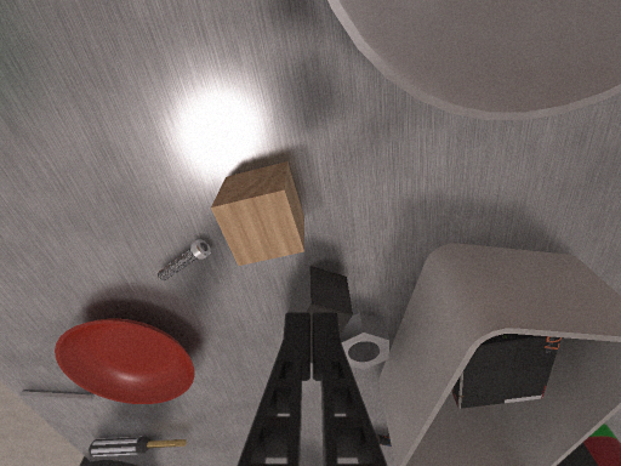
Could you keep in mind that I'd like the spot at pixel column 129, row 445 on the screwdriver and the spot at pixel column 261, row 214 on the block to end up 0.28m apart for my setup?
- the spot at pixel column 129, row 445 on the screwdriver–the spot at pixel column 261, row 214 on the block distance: 0.331m
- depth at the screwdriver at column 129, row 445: 0.346m
